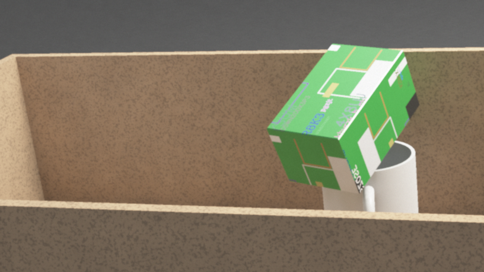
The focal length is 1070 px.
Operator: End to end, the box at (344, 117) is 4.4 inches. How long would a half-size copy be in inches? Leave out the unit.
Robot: 2.2
